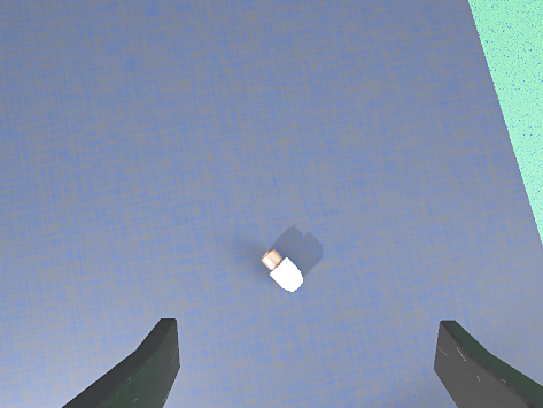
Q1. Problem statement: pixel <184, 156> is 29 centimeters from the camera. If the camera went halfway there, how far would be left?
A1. 14.5 centimeters

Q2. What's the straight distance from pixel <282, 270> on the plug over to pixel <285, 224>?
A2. about 4.1 centimeters

